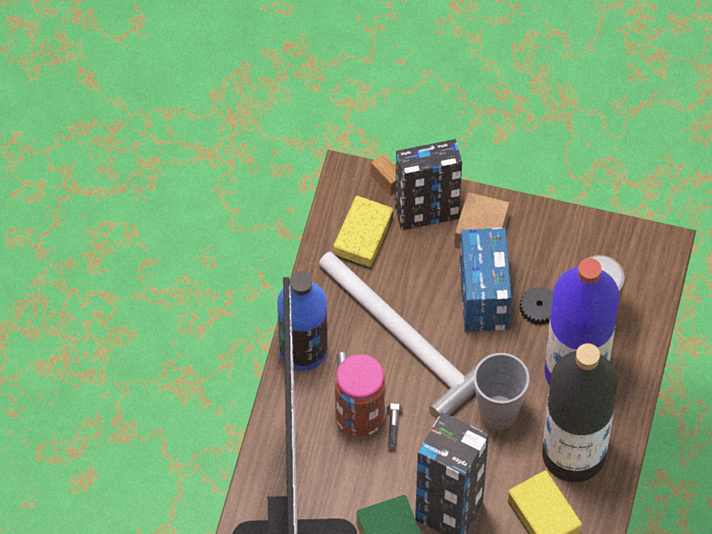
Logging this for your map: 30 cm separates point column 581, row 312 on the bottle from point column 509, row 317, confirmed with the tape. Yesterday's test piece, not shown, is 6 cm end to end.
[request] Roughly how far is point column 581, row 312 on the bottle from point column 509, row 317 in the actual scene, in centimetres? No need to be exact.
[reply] 30 cm
